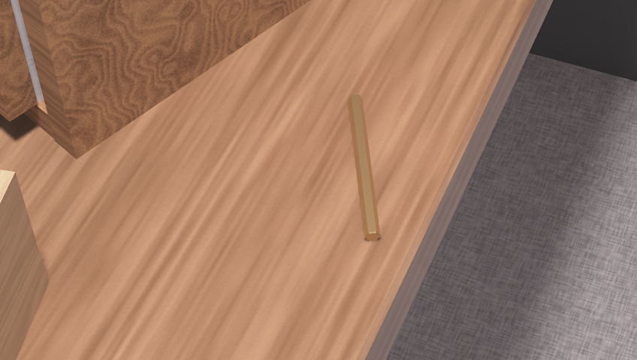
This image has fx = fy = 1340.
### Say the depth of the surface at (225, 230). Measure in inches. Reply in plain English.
The surface at (225, 230) sits about 17.3 inches away.

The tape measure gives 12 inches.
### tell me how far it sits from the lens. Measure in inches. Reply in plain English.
12 inches from the camera.

